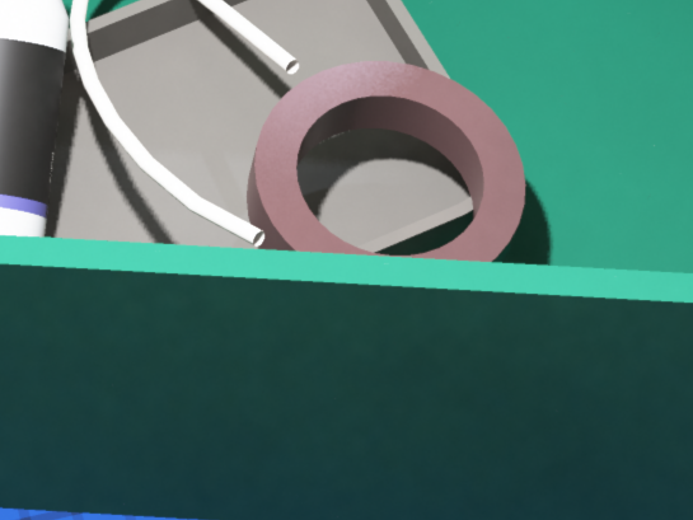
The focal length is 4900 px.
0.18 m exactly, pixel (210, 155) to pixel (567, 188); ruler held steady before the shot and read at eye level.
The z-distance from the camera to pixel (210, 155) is 2.45 m.
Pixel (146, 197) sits 2.44 m from the camera.
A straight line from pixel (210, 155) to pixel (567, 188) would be 0.18 m long.
